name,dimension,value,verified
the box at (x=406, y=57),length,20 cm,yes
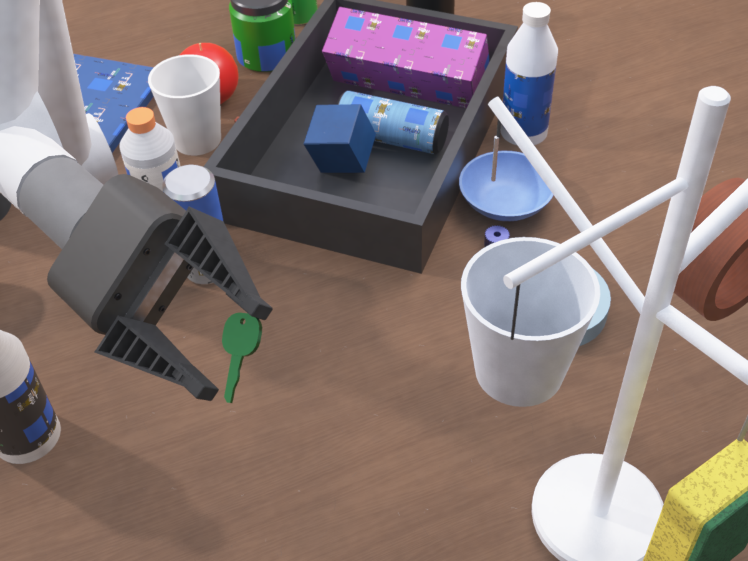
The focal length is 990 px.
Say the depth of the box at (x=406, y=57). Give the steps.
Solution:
Real span ≈ 20.0 cm (as stated)
Endpoints: (327, 40), (483, 73)
Apparent span = sqrt((483 - 327)^2 + (73 - 40)^2) = 159 px
Depth = focal length * real span / apparent span = 990 * 20.0 / 159 = 124.5 cm
